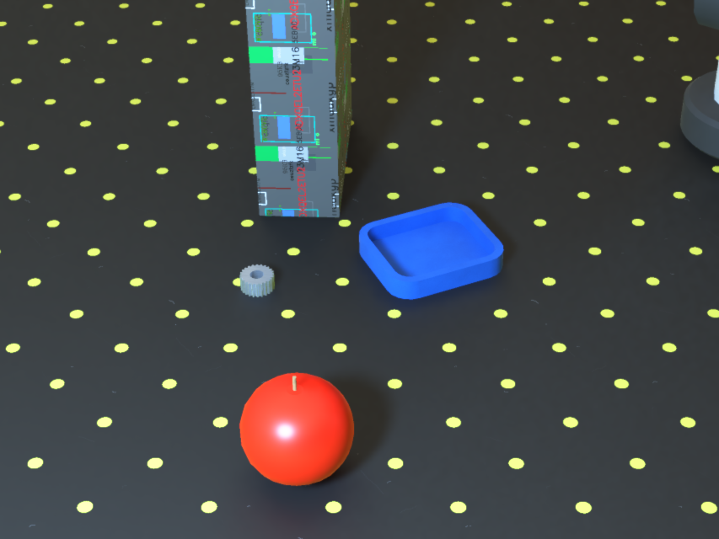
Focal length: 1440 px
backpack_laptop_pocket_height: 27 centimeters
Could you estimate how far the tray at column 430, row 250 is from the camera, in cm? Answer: Its depth is about 112.6 centimeters.
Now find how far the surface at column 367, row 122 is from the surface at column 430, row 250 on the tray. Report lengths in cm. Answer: Roughly 20.7 centimeters.
